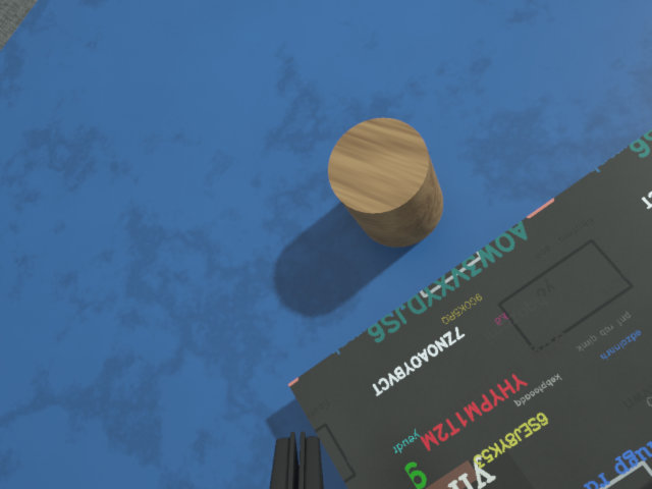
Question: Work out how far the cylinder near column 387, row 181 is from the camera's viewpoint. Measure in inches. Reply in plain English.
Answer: It's roughly 6.6 in from the lens.

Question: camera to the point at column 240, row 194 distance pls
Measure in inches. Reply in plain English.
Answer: About 8.6 in.

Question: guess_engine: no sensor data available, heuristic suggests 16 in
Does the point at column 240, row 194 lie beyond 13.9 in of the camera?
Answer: no

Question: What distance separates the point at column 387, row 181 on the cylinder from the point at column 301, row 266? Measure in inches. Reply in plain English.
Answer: 2 in

